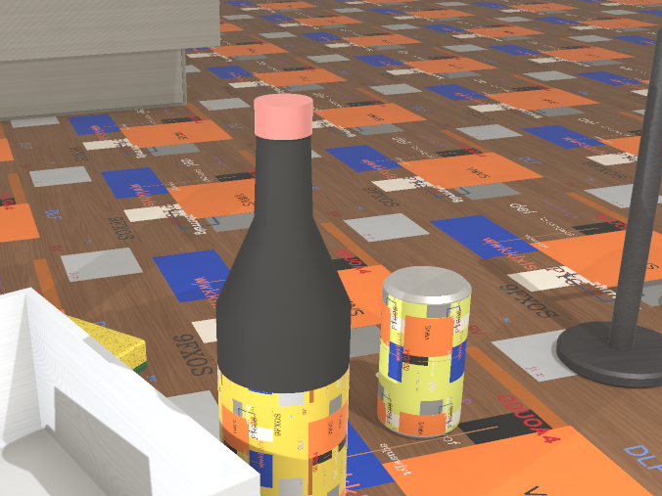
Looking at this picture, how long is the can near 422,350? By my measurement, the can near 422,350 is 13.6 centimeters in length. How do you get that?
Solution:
True size = 13.6 cm (as stated)
So the length is 13.6 cm.
